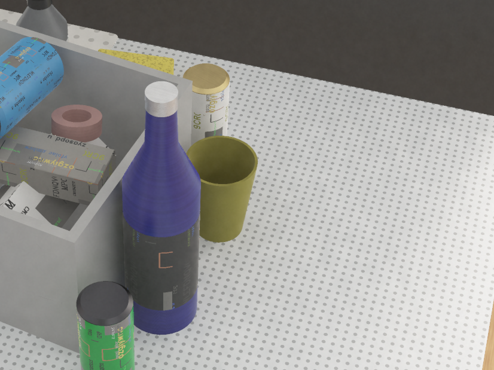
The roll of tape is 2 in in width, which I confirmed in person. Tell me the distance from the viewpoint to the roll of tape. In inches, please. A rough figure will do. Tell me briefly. 49 in.
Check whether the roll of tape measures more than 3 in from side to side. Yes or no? no
